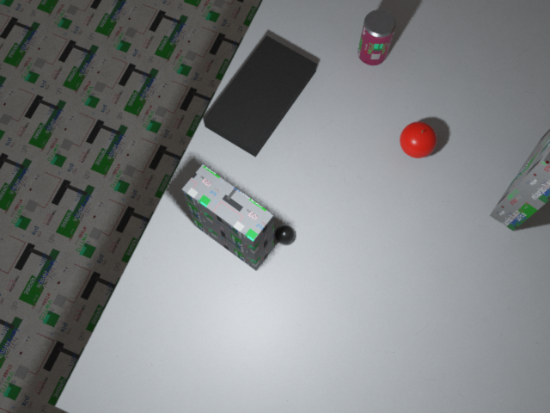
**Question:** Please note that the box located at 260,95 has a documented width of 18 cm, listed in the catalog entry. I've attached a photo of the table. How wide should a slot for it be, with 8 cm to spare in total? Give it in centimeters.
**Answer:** 26 cm

